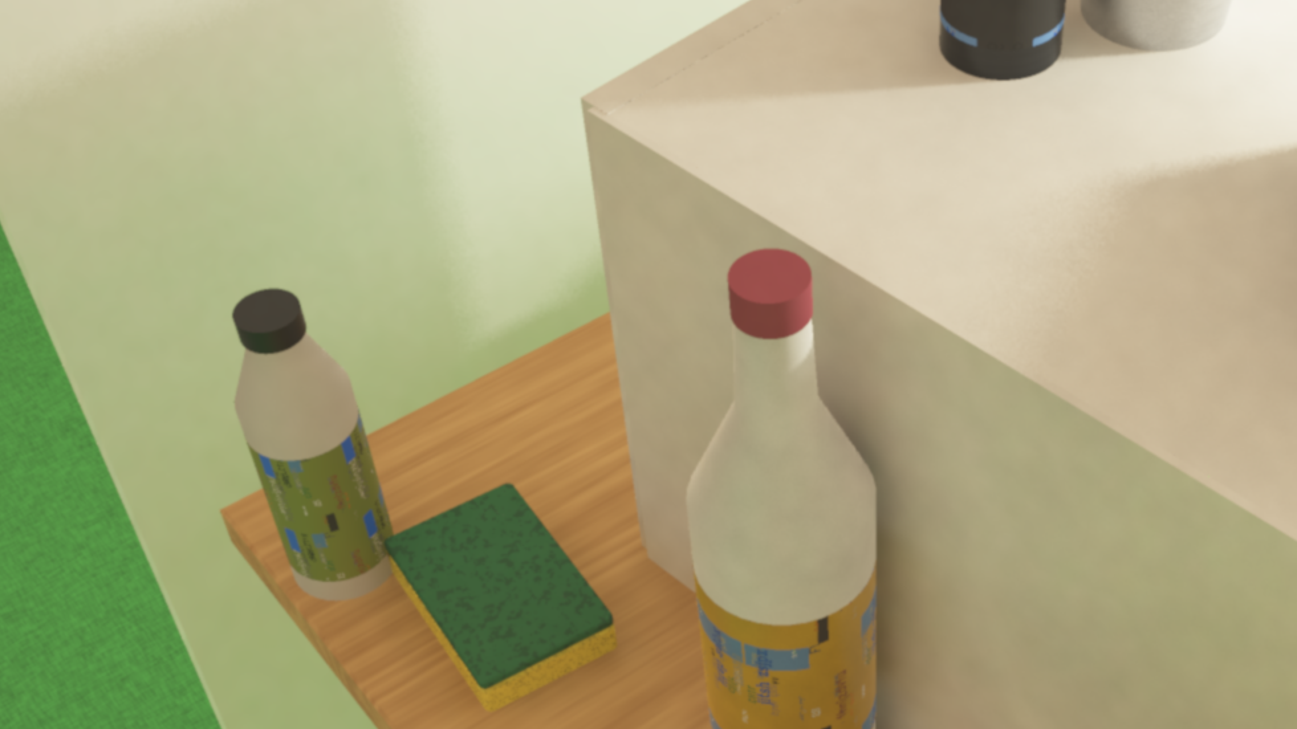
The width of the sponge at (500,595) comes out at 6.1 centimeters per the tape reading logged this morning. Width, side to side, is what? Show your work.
Real span = 6.1 cm (given)
So the width is 6.1 cm.
